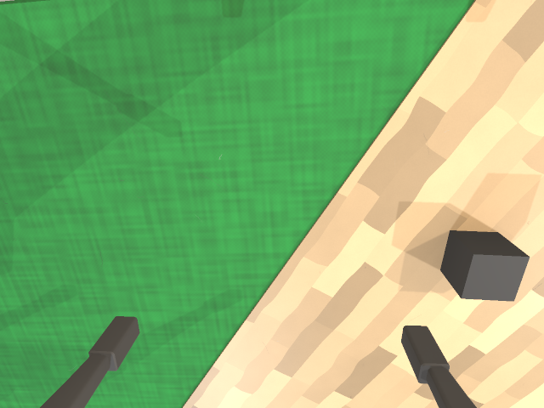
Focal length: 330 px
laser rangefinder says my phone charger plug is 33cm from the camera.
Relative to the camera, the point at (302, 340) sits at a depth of 25cm.
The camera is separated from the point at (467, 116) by 18cm.
